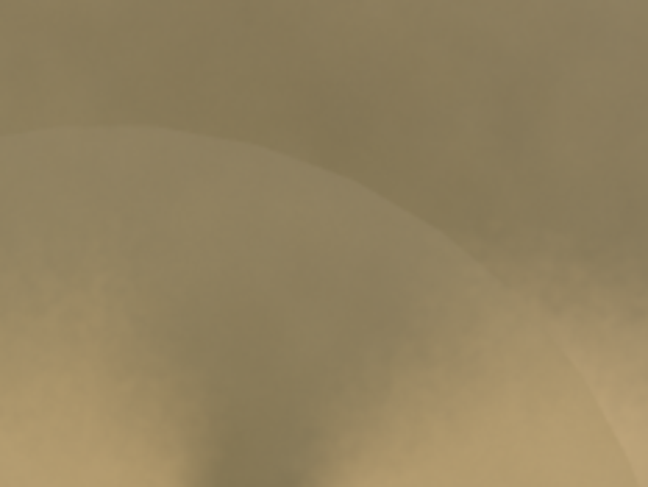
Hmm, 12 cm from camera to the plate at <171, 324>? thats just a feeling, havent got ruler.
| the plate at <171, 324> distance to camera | 14.2 cm |
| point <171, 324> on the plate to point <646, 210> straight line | 6.3 cm |
